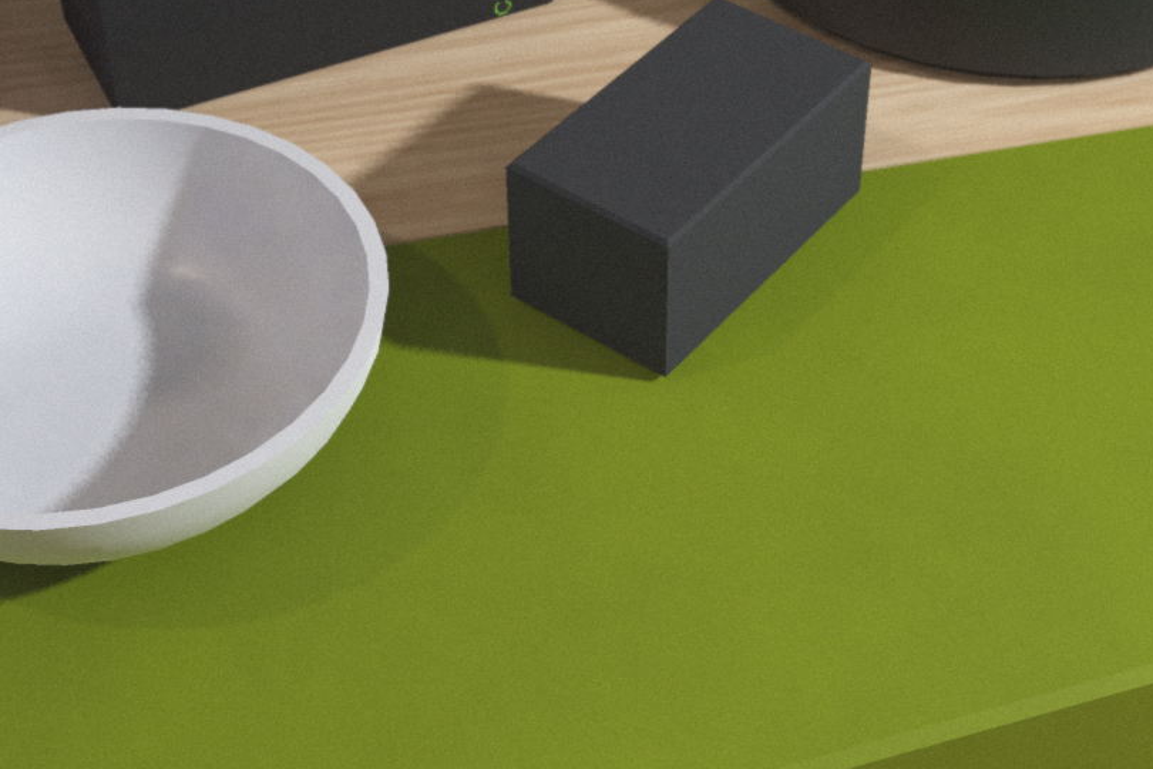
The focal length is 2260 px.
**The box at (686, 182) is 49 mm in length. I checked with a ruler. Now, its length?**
49 mm.

